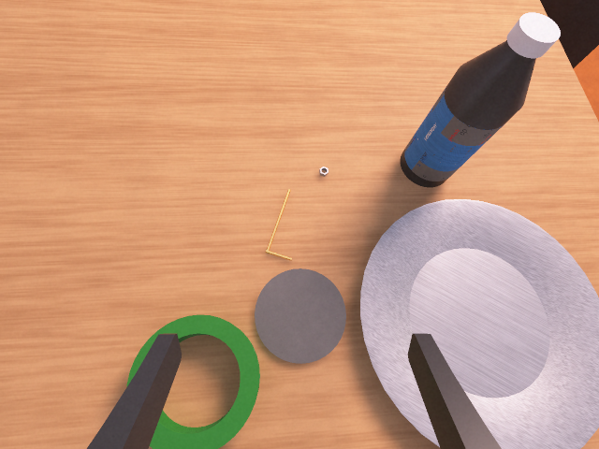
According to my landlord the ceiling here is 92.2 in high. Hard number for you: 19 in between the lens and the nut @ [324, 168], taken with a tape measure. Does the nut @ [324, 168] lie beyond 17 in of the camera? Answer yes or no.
yes
